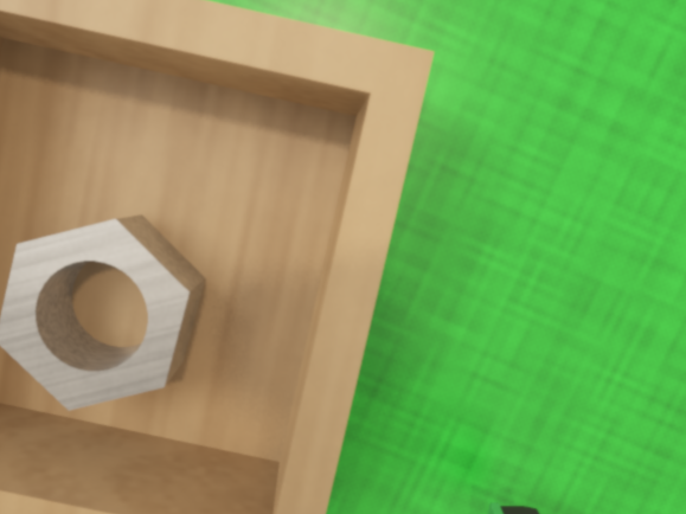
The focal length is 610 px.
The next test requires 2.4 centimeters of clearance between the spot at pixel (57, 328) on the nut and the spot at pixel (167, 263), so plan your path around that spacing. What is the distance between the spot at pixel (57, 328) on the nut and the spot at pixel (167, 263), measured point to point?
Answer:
Around 2.7 centimeters
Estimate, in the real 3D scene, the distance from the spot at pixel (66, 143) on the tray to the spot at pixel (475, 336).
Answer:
Around 9.5 centimeters
